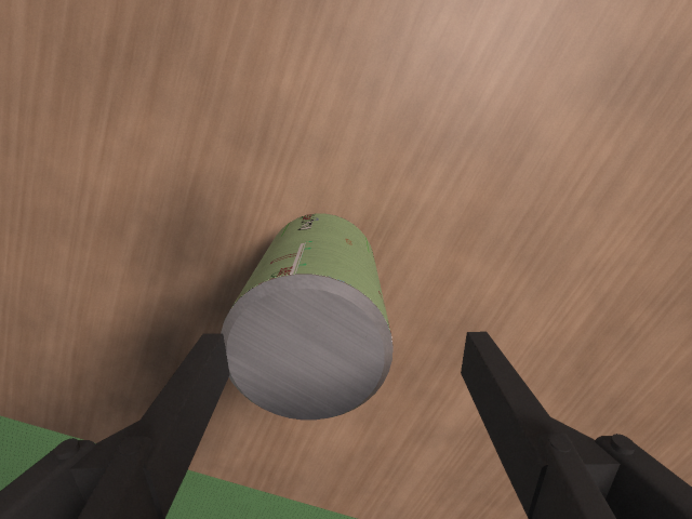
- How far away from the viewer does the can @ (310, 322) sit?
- 0.139 metres
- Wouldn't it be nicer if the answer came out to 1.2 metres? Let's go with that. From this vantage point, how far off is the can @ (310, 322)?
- 0.139 metres
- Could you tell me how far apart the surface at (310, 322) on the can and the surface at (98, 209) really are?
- 0.188 metres
